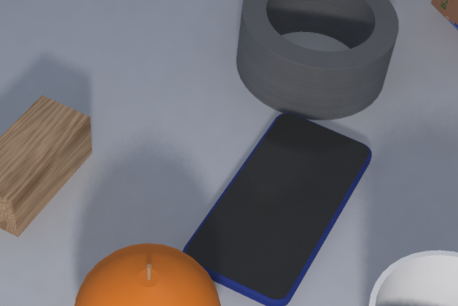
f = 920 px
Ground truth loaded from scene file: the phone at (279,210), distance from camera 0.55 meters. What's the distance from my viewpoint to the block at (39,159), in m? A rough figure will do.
0.52 meters
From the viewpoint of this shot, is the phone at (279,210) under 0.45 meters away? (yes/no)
No
